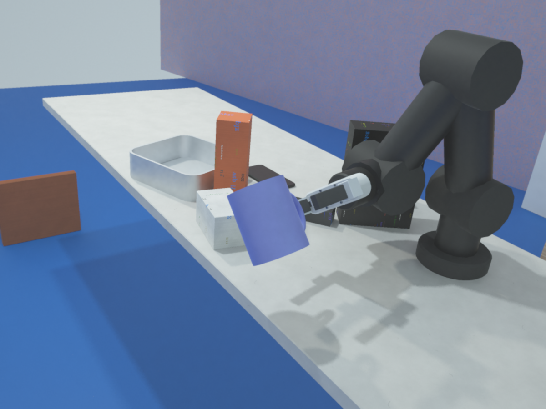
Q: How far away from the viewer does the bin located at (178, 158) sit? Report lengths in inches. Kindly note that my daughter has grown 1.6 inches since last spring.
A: 56 inches
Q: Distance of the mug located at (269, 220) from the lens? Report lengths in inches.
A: 28.8 inches
